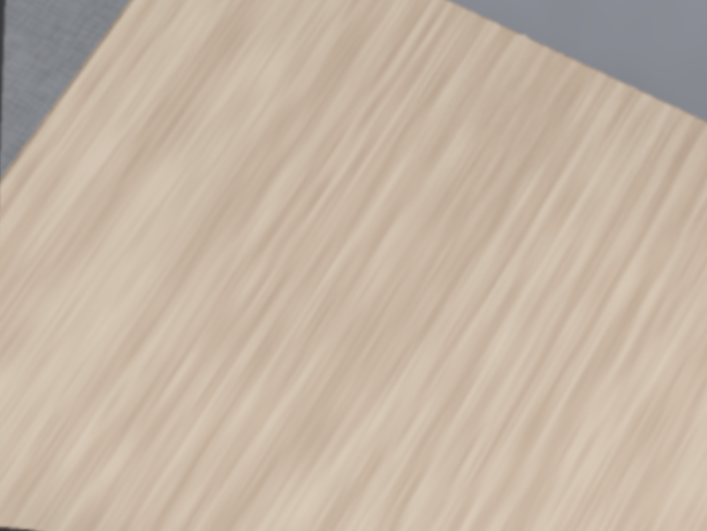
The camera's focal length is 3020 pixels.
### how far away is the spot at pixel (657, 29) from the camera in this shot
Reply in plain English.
Around 118.9 cm.

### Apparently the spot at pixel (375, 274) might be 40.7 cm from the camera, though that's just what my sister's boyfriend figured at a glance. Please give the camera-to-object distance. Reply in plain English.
It's roughly 93.8 cm from the lens.

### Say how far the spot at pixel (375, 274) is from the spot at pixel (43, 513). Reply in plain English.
Around 13.1 cm.

